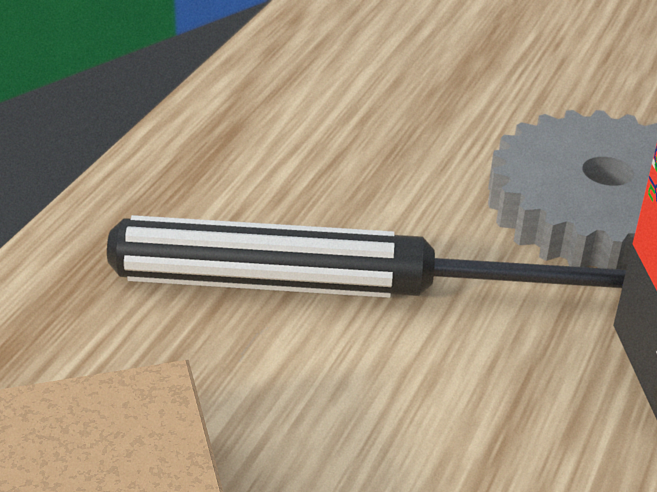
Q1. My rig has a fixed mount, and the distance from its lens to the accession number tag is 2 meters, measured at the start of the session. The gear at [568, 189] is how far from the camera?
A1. 0.319 meters

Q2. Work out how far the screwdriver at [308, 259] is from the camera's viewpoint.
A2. 0.291 meters

